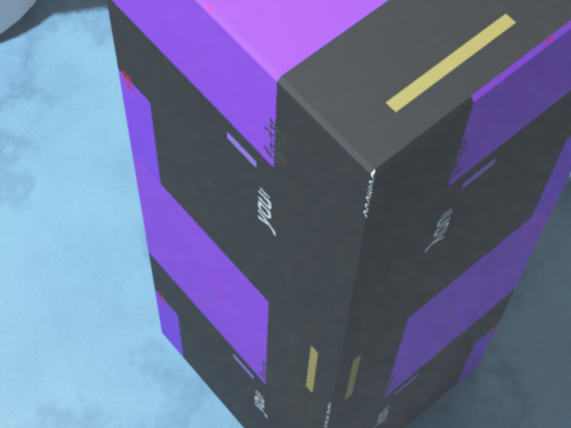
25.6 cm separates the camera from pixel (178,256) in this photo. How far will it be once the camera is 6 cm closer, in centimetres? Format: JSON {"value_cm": 19.6}
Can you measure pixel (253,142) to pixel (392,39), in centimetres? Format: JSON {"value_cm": 2.9}
